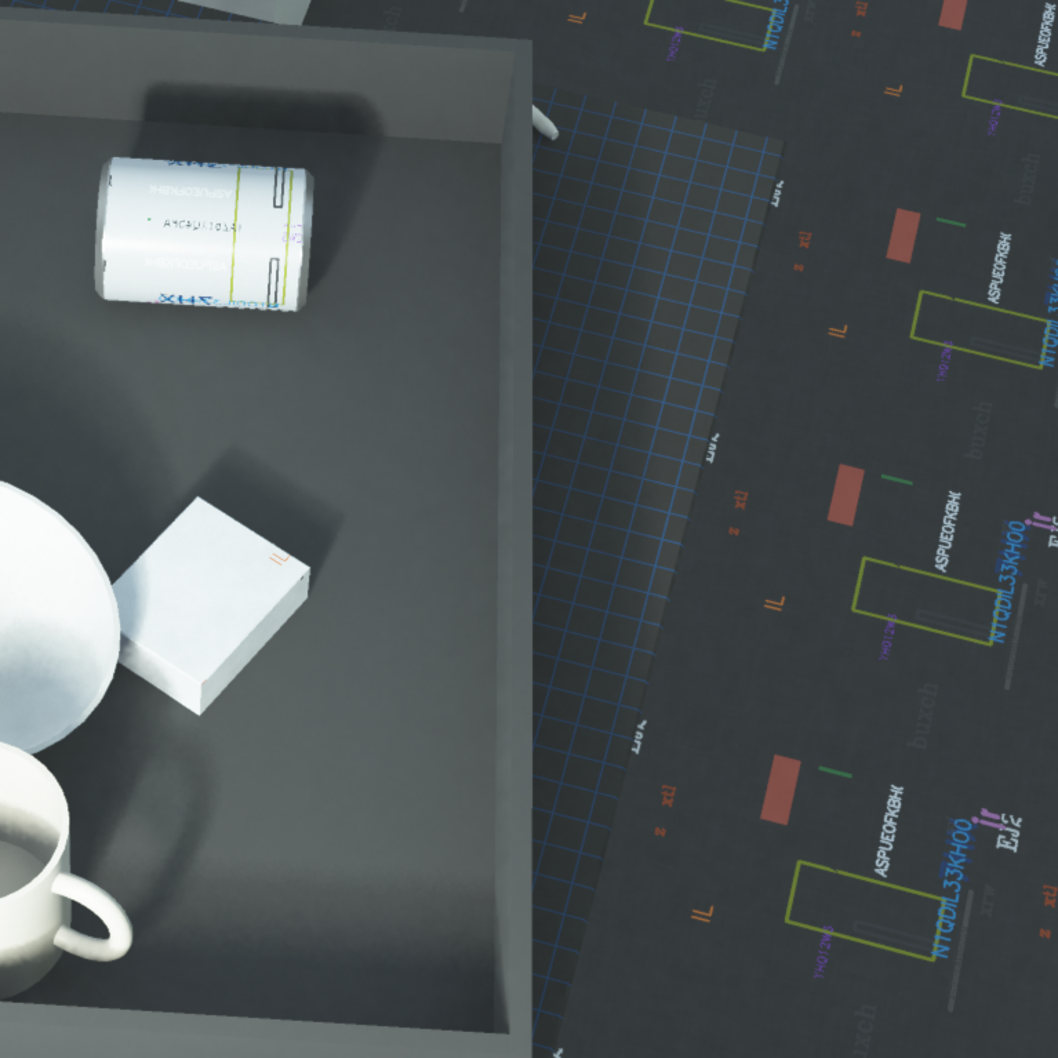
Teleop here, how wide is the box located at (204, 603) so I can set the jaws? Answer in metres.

Somewhere near 0.09 m.

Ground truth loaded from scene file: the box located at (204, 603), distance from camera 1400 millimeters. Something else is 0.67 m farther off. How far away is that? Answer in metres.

It works out to 2.07 m.

